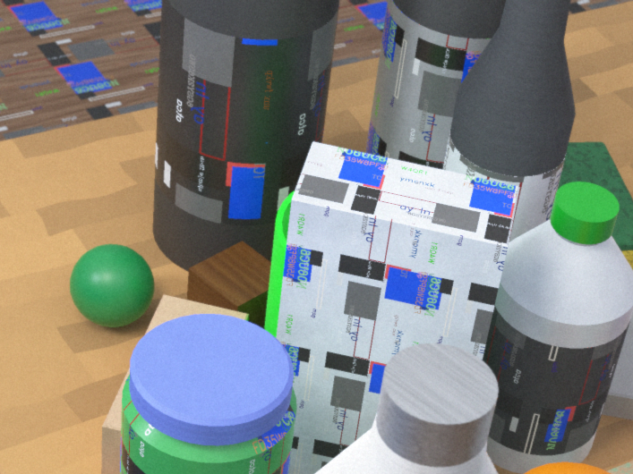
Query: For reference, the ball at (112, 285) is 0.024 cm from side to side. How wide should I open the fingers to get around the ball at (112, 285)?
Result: It looks closer to 4.2 cm, so I'd double-check that 0.024 cm.
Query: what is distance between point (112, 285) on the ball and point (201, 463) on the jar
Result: 21.1 cm
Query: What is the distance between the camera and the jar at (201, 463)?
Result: 67.3 cm
